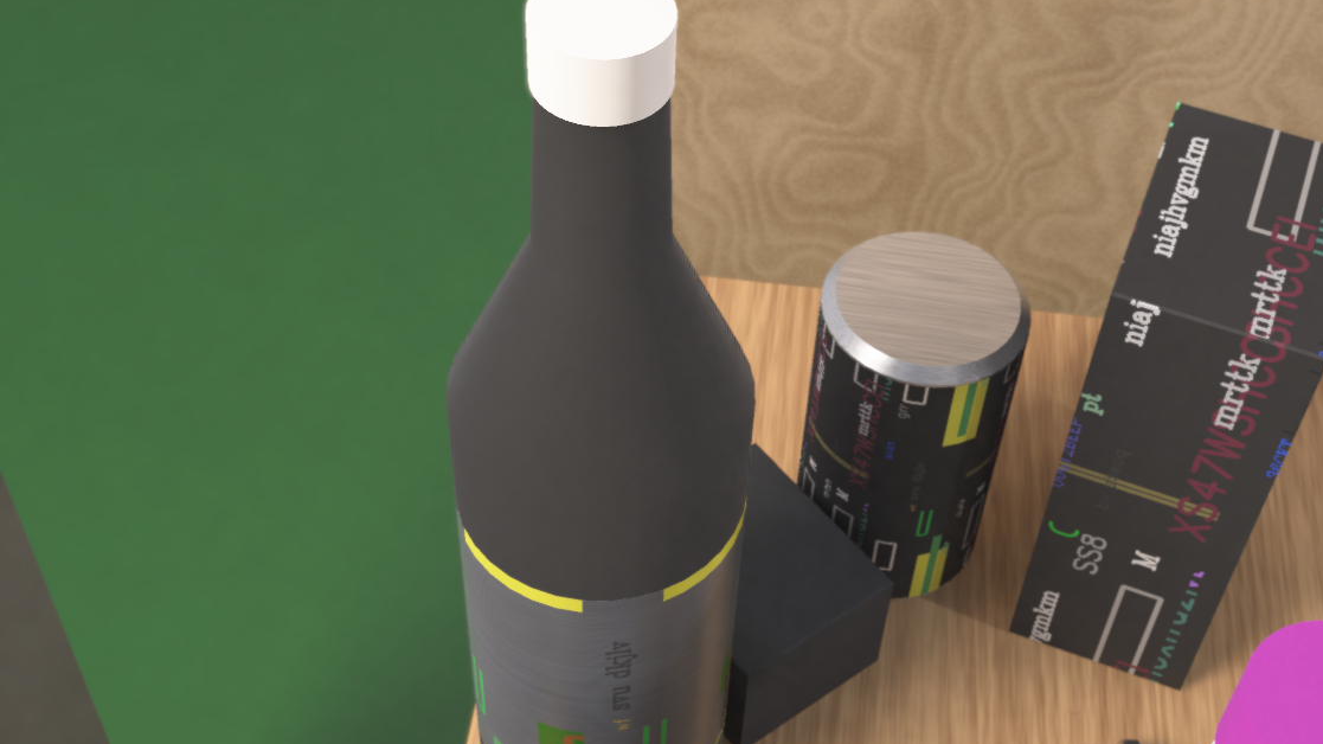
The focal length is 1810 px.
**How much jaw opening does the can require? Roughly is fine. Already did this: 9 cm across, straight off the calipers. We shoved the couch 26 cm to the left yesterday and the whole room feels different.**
9 cm

